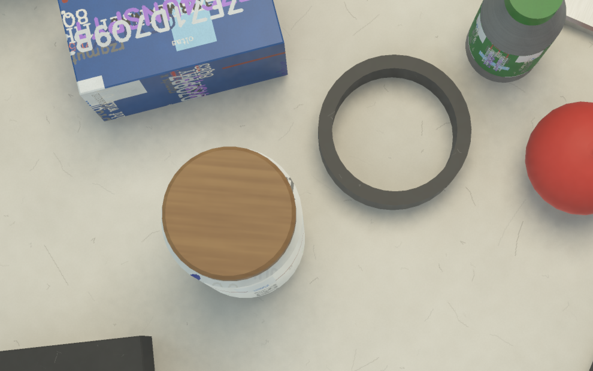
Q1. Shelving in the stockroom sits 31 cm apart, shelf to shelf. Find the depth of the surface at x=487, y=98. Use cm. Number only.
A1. 72

